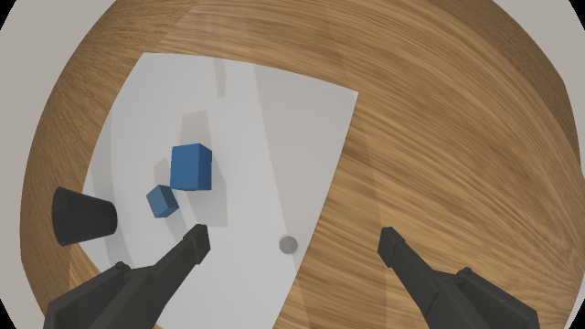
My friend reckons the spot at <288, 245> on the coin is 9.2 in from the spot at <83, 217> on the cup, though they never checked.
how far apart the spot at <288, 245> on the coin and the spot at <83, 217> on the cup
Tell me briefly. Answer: approx 10.6 in
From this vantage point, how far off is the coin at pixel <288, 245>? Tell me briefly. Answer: About 7.9 in from the camera.
